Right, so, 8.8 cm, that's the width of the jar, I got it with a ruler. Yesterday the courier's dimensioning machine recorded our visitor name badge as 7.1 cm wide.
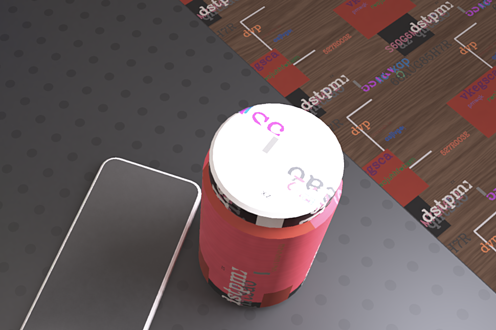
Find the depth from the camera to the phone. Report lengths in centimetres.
56.3 cm
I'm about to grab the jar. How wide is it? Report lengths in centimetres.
8.8 cm
